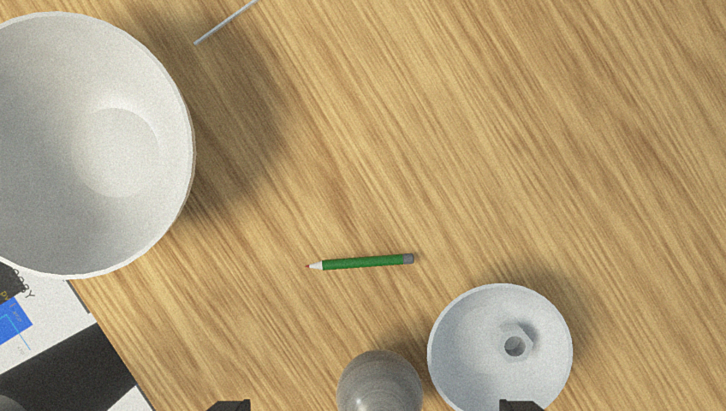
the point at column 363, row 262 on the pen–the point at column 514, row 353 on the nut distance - 14.2 cm.
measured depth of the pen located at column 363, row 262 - 35 cm.
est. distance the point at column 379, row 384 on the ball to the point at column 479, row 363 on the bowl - 10.1 cm.
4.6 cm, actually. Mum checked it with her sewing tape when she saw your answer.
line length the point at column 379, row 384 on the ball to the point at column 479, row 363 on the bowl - 4.6 cm.
